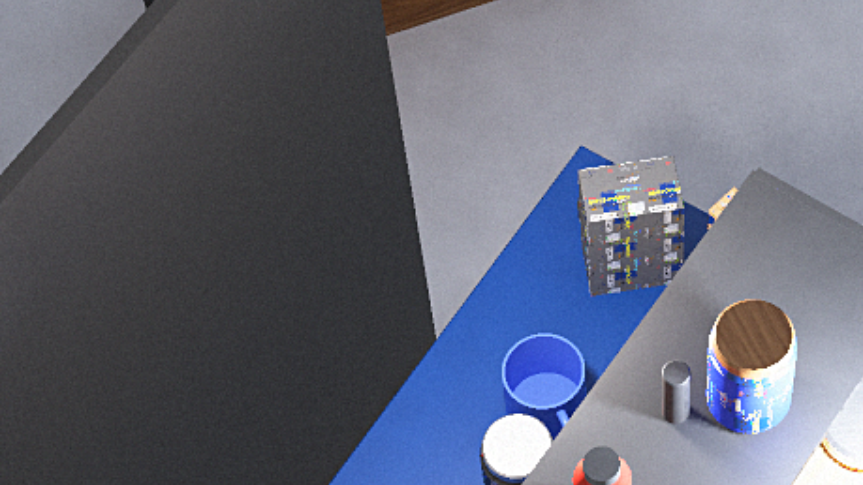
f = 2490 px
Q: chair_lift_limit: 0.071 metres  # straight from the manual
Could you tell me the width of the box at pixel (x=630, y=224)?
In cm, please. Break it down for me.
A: Depth ≈ 260.8 cm
Edge pixels: (582, 233), (684, 218)
Span in pixels = √((684 − 582)² + (233 − 218)²) = 103 px
Real span = depth × span in pixels / focal length = 260.8 × 103 / 2490 = 10.8 cm
